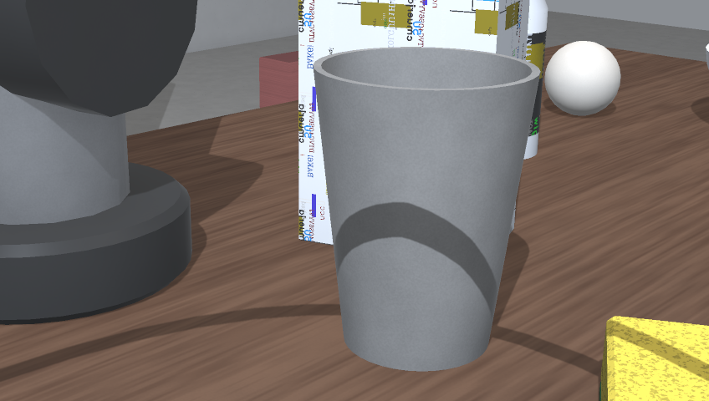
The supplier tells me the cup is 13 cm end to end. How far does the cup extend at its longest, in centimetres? According to the information above, 13 cm.
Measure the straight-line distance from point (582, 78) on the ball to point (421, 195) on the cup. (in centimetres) I get 42.7 cm.
